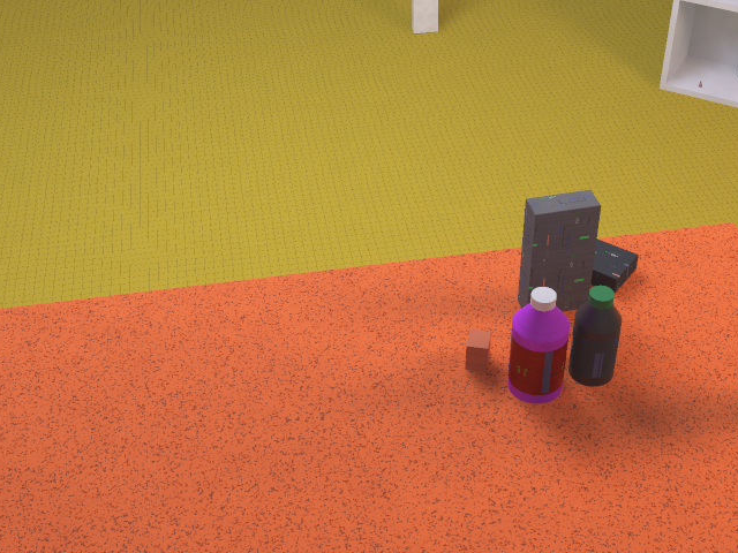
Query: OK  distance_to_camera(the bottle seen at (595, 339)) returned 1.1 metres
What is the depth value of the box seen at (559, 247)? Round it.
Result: About 1.2 metres
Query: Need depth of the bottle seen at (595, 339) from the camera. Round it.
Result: 1.1 metres
